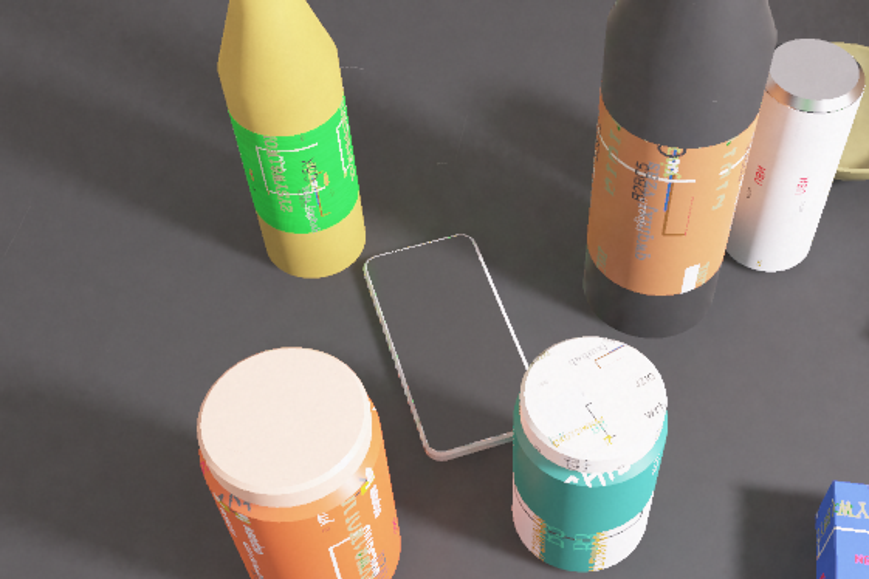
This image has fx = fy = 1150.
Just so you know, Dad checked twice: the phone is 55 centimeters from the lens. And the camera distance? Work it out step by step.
Distance from the camera = 55.0 cm (as stated)
Answer: 55.0 cm
